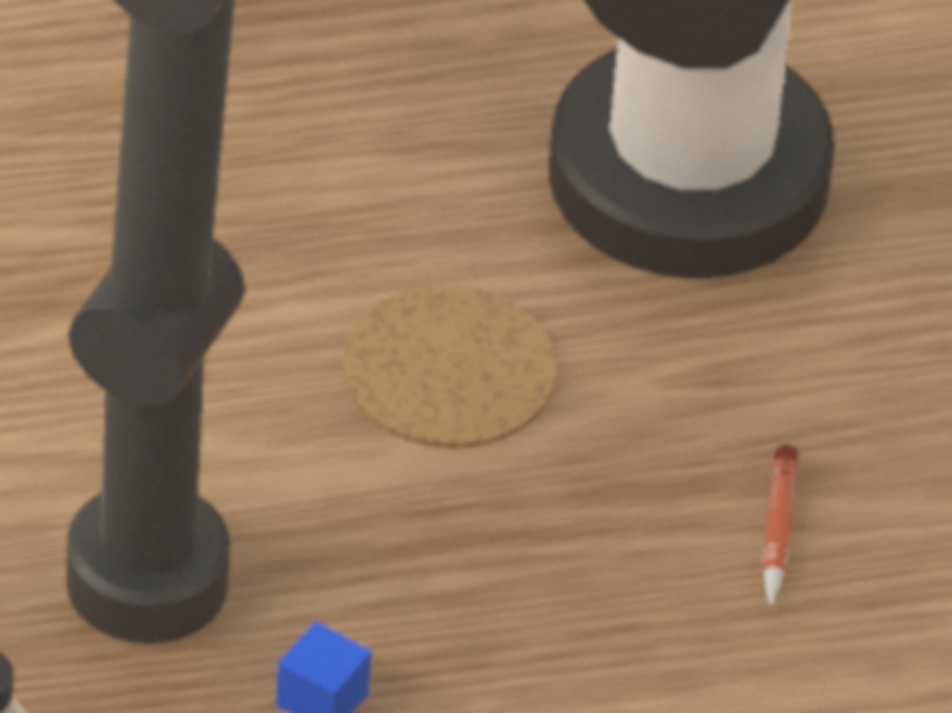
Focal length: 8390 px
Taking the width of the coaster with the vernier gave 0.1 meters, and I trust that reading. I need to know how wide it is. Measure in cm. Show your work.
Real size = 10.0 cm, as given
So the width is 10.0 cm.
